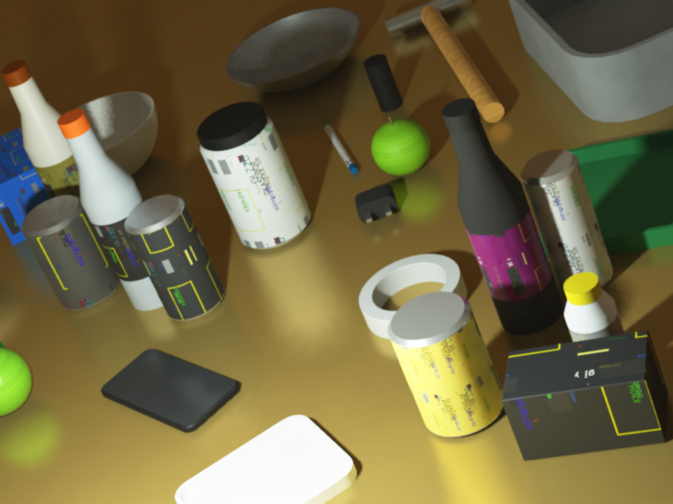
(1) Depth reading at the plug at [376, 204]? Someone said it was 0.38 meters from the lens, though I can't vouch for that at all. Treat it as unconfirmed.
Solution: 1.83 meters
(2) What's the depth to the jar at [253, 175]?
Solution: 1.82 meters
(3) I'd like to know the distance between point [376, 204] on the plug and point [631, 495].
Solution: 0.56 meters
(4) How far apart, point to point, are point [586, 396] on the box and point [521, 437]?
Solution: 0.07 meters
